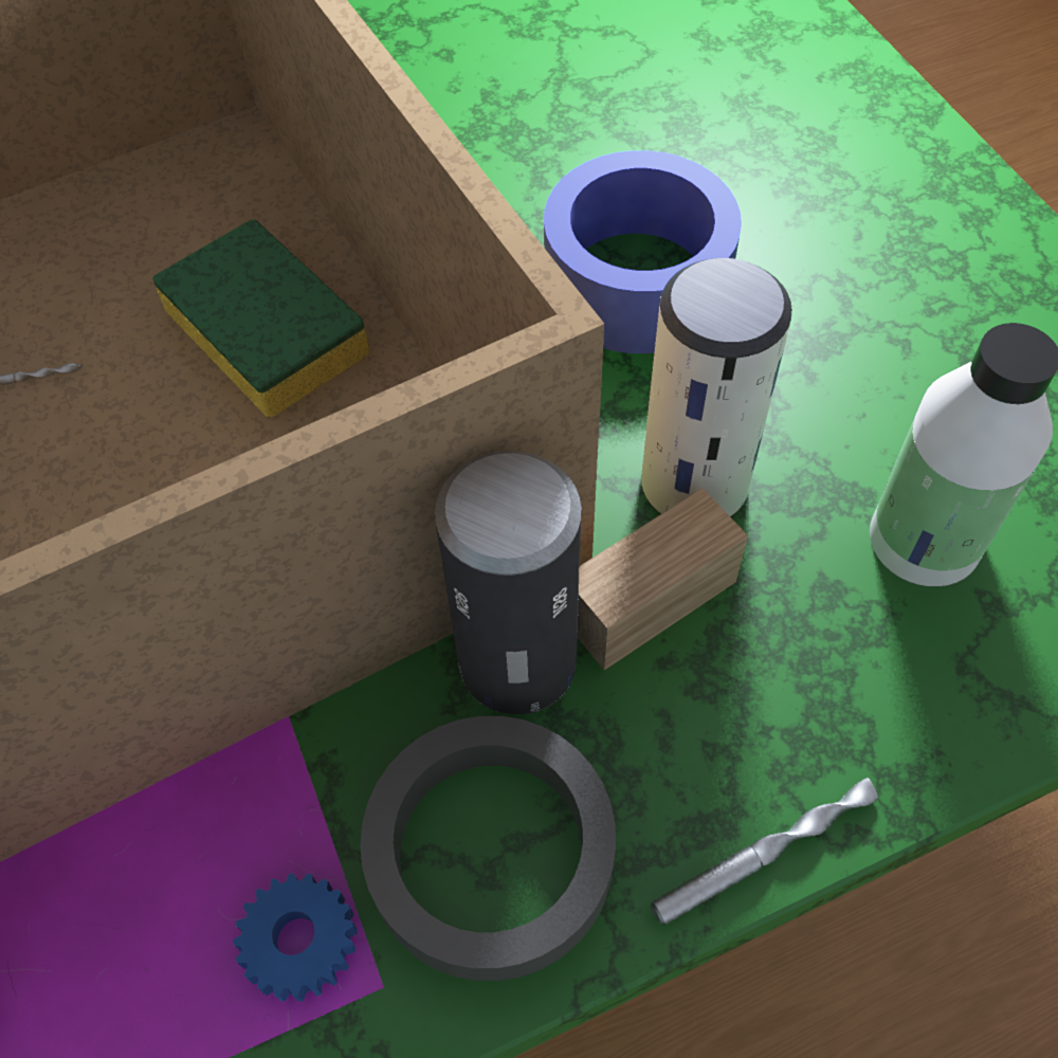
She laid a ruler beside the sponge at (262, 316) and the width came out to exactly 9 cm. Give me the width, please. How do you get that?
True span = 9.0 cm (as stated)
Answer: 9.0 cm
